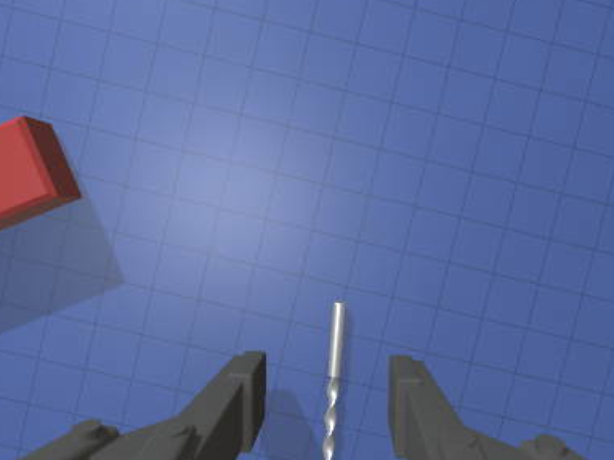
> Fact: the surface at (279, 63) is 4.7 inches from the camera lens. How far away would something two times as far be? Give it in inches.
9.4 inches
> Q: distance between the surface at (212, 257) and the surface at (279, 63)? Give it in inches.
approximately 2.4 inches
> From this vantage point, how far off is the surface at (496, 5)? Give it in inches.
approximately 4.5 inches
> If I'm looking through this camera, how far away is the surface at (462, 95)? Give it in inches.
approximately 4.6 inches
